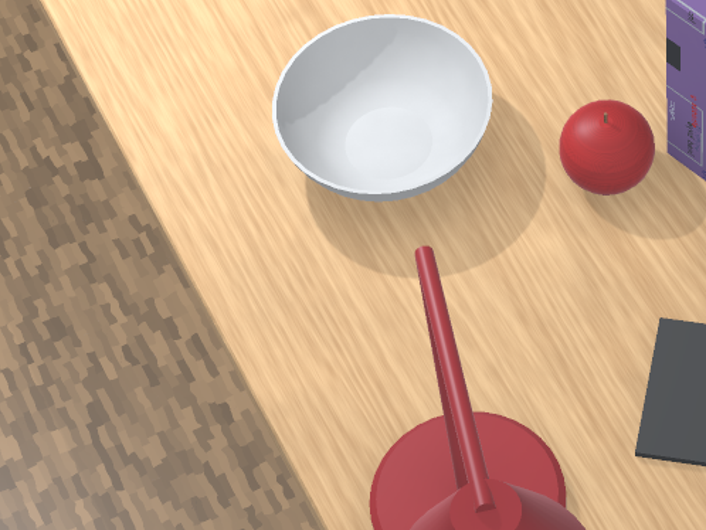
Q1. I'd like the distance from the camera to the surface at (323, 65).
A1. The camera is separated from the surface at (323, 65) by 1.89 metres.

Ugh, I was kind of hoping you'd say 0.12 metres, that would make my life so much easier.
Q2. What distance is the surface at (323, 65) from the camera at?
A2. The camera depth at the surface at (323, 65) is 1.89 metres.

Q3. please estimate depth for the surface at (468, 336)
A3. Seen from the camera, the surface at (468, 336) lies at a depth of 1.79 metres.

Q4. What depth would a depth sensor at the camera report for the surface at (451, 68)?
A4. Measured from the camera, the surface at (451, 68) is 1.88 metres away.

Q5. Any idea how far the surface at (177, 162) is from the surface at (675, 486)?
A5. As the crow flies, the surface at (177, 162) to the surface at (675, 486) is 0.46 metres.

